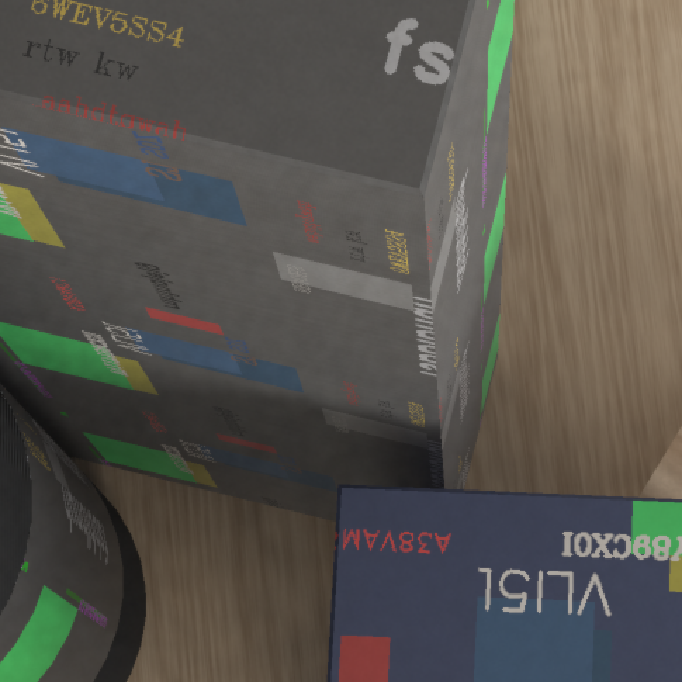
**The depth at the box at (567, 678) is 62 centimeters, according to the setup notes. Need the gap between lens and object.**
62 centimeters.

